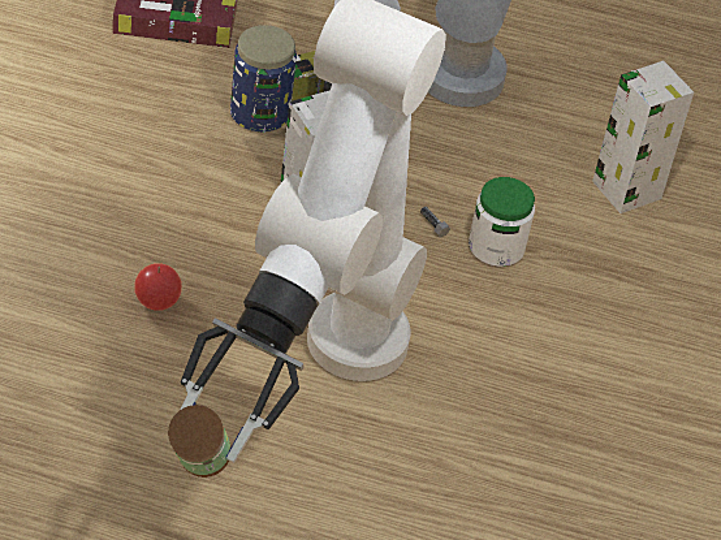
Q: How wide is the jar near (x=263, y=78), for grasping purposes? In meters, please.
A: 0.08
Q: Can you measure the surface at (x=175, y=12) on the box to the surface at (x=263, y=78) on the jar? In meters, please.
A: 0.25
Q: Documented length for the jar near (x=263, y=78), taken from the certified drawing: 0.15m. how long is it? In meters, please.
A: 0.15
